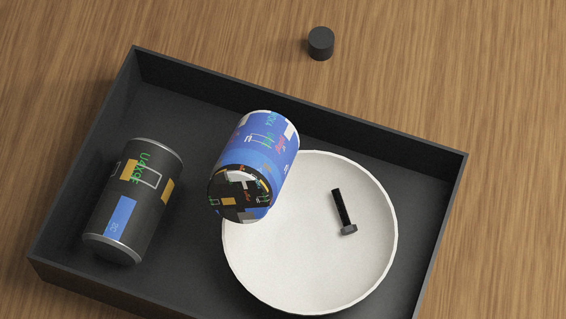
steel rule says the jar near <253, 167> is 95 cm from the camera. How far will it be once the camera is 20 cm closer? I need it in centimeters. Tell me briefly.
That comes to 75 cm.
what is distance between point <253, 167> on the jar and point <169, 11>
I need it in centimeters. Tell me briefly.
A string stretched from point <253, 167> on the jar to point <169, 11> would measure 33.1 cm.
